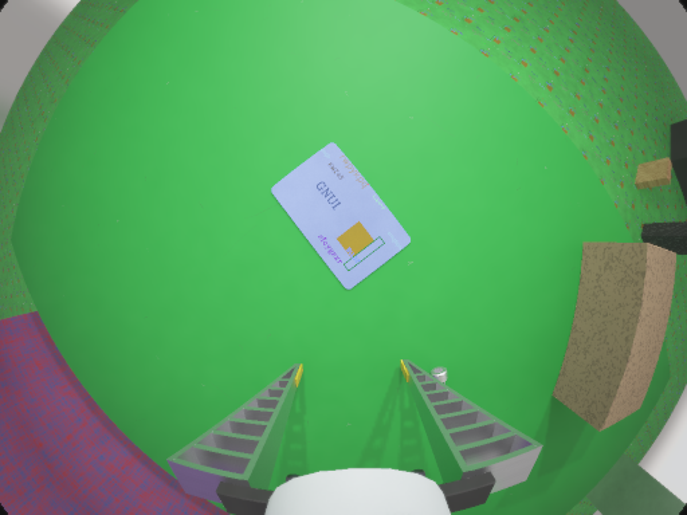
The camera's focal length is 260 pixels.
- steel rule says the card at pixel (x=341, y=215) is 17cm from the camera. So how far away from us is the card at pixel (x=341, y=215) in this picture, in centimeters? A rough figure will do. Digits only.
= 17
